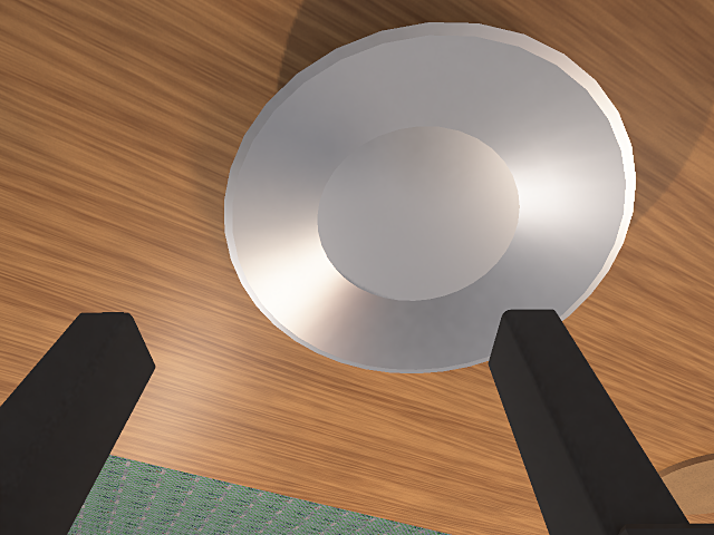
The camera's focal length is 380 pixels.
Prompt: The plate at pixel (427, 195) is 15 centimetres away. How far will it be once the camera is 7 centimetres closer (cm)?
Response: 8 centimetres

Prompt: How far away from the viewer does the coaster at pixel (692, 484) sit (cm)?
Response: about 28.8 centimetres

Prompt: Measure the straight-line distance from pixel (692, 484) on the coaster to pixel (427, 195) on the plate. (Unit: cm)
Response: about 32.4 centimetres

